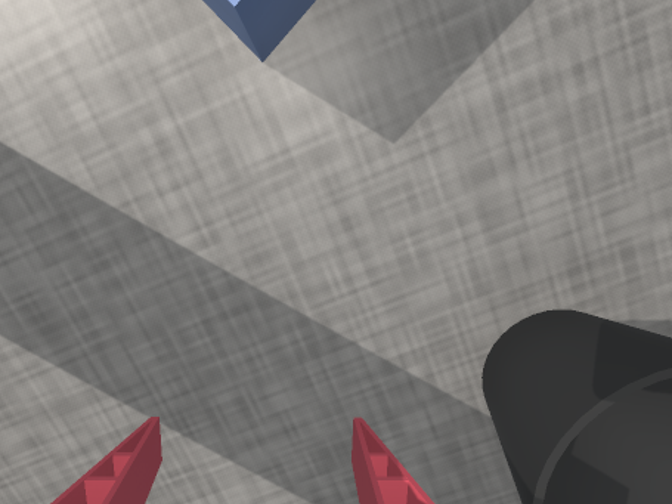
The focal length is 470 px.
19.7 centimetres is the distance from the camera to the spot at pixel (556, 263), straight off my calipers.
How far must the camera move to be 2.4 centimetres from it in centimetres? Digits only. 17.3
